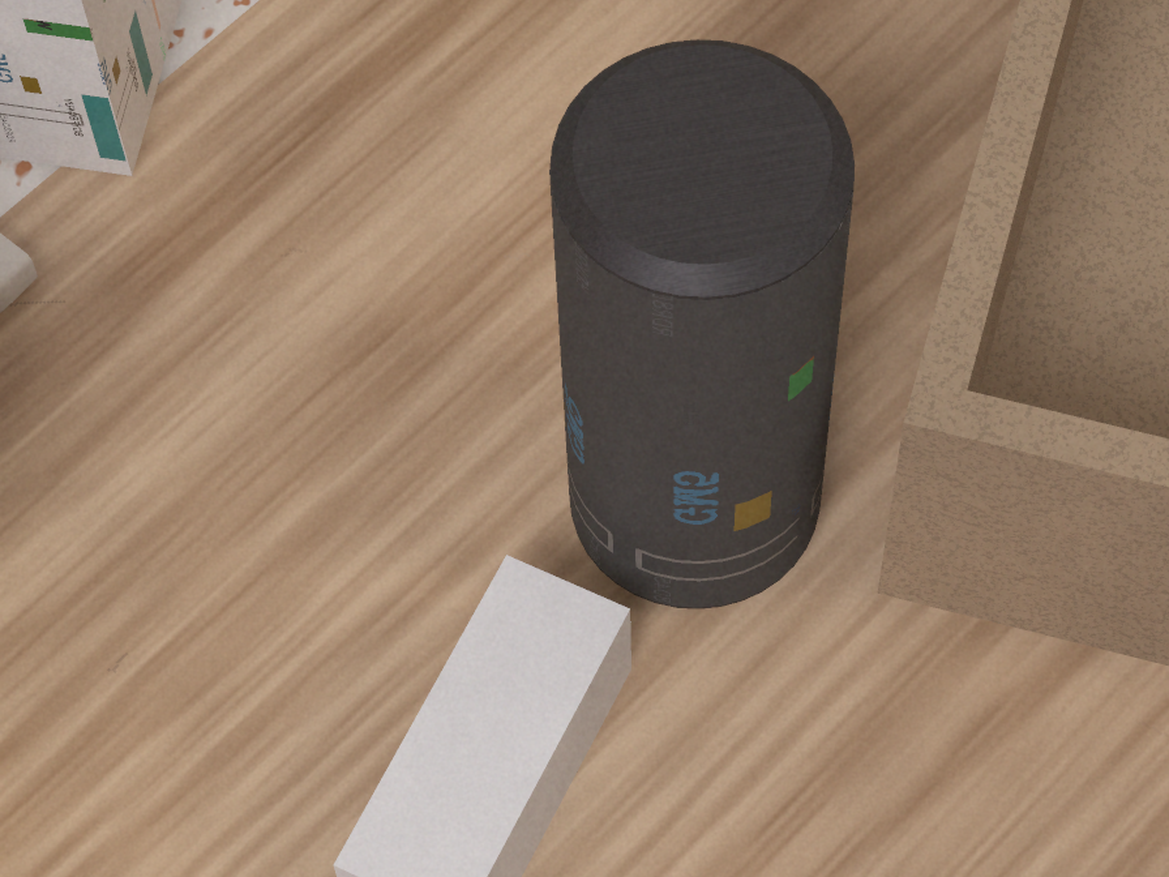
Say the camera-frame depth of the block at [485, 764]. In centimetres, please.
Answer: ~58.4 centimetres.
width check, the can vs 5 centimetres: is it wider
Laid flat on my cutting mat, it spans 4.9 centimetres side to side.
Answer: No.
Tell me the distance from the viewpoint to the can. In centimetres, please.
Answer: ~49.4 centimetres.
